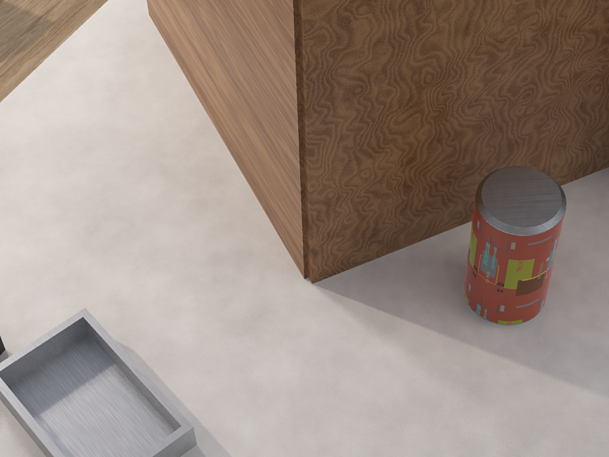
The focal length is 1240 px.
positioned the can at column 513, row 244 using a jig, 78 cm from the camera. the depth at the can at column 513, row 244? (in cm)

That's 78 cm.

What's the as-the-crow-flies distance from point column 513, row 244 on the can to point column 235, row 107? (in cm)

I get 23.5 cm.

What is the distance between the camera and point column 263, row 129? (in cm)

That's 84 cm.

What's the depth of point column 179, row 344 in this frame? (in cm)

That's 85 cm.

